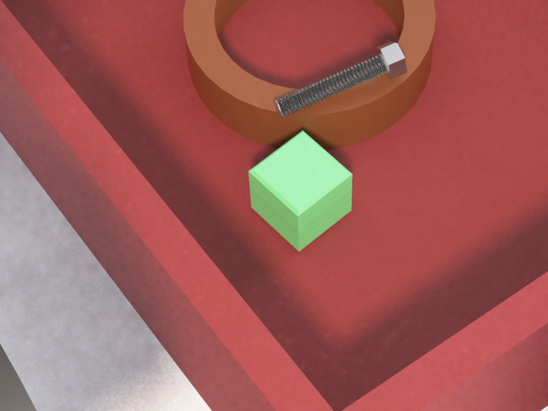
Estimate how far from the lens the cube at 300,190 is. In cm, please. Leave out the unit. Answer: 53.1
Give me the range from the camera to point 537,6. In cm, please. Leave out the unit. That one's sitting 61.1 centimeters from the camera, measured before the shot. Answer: 61.1
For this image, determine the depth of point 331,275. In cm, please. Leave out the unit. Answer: 54.3
